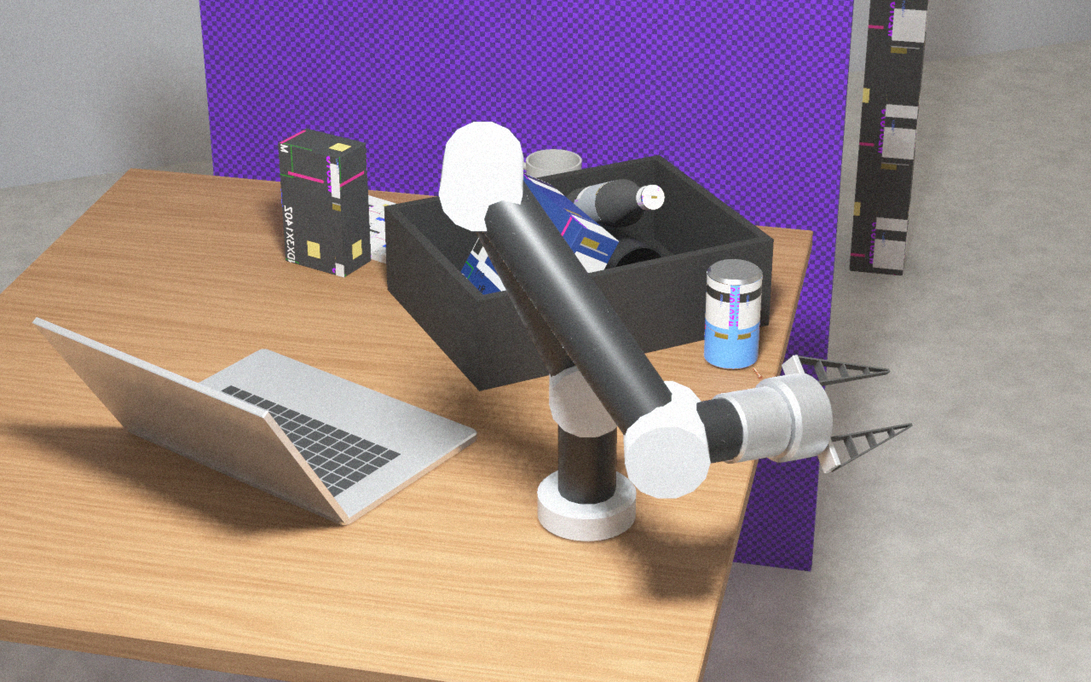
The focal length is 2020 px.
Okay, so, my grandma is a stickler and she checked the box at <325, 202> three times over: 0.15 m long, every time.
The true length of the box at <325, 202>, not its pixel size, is 0.15 m.
